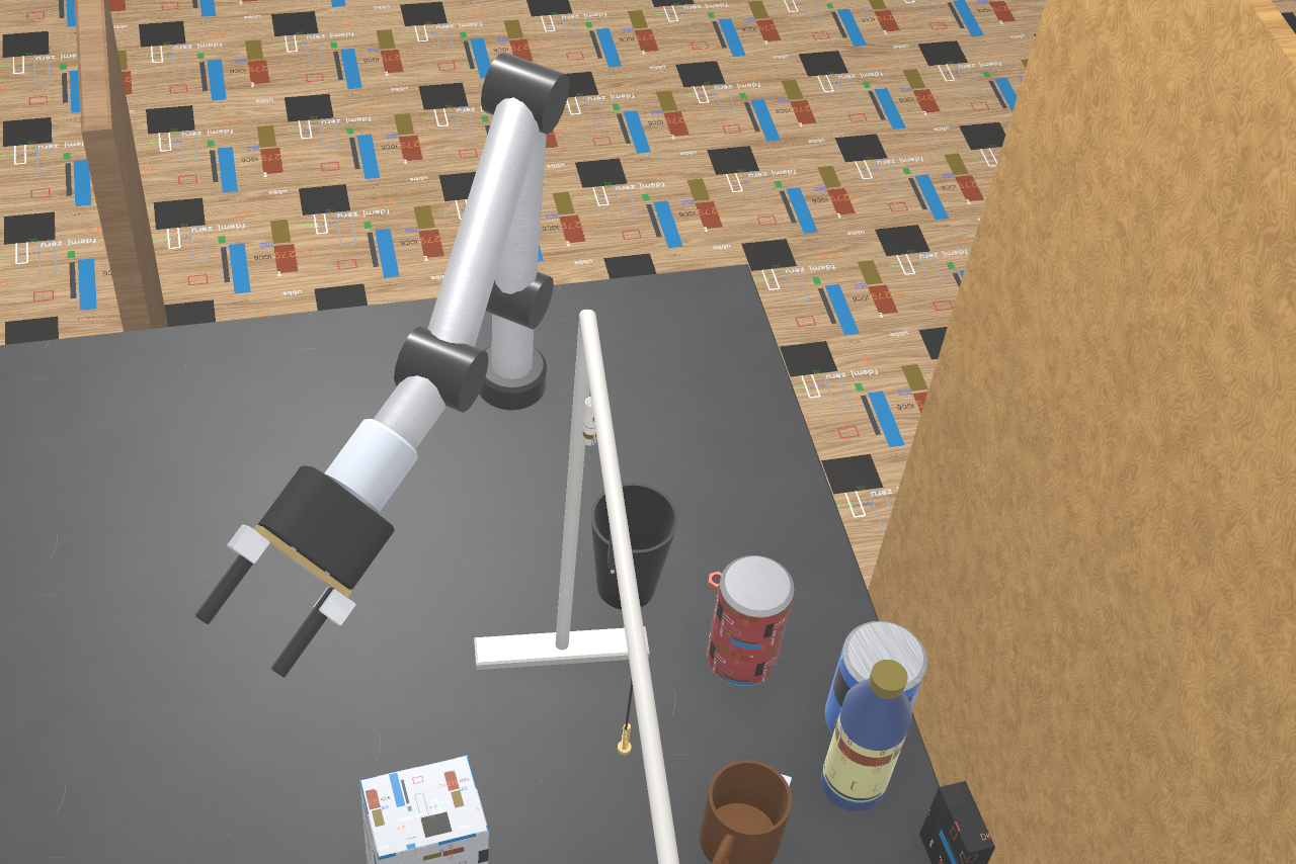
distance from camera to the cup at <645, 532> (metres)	1.7
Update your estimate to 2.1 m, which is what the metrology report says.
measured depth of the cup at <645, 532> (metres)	2.1
